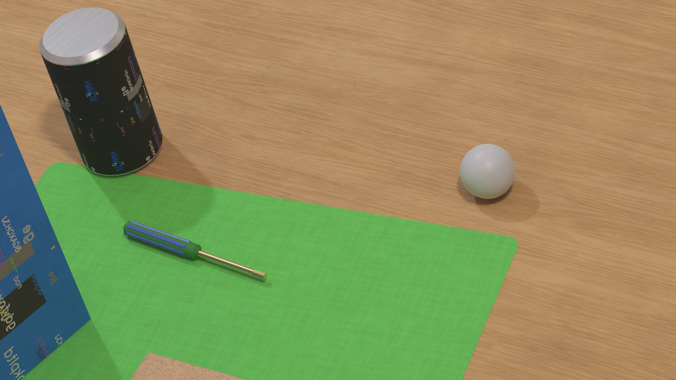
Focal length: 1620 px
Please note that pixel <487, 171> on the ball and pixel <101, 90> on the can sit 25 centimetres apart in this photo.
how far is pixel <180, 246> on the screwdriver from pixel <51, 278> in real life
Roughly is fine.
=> 9 centimetres
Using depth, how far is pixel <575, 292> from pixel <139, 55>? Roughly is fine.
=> 40 centimetres
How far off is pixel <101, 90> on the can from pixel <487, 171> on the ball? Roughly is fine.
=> 25 centimetres
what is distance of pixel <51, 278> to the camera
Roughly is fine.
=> 95 centimetres
